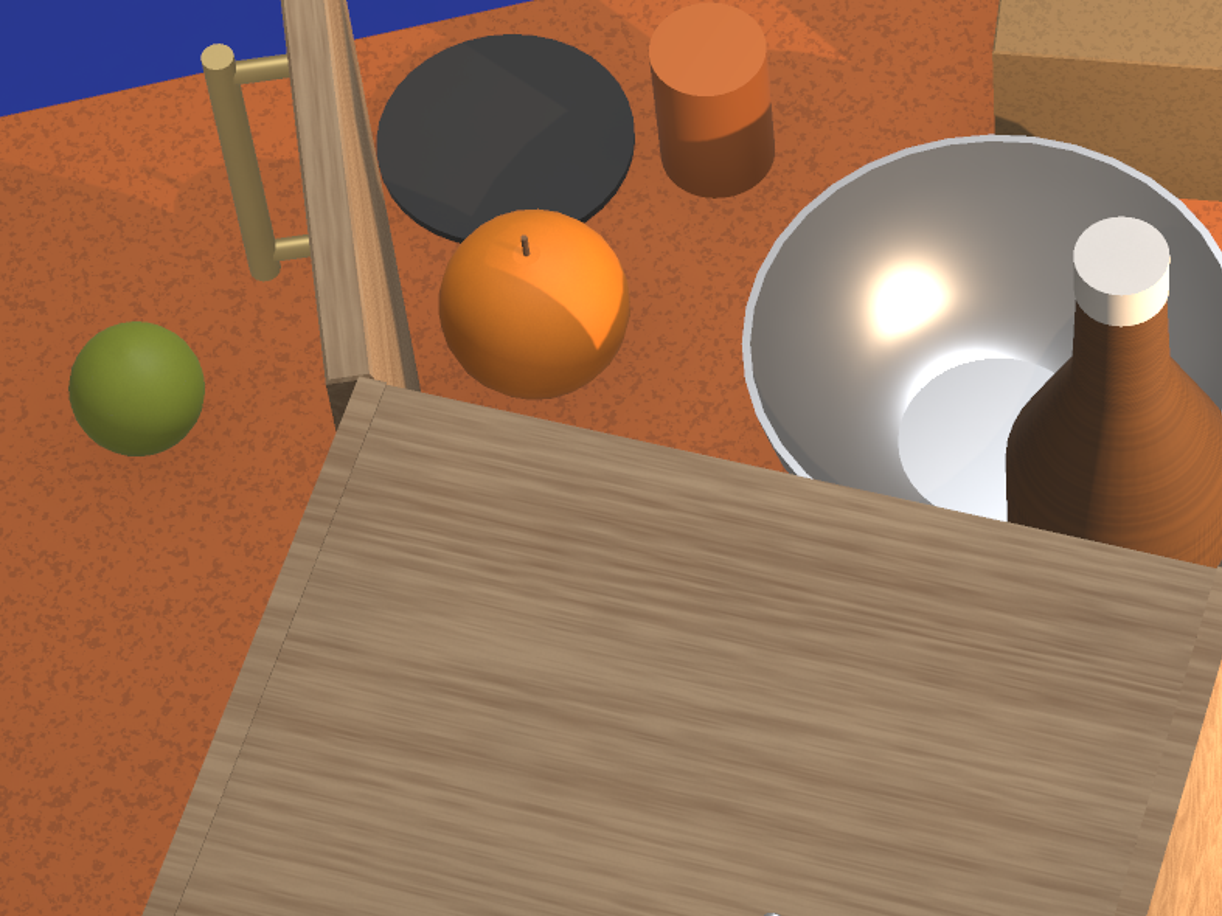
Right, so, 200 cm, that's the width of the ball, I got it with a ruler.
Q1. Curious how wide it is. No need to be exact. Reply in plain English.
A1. I think there's been a mix-up: it looks like 5 cm, not 200 cm.

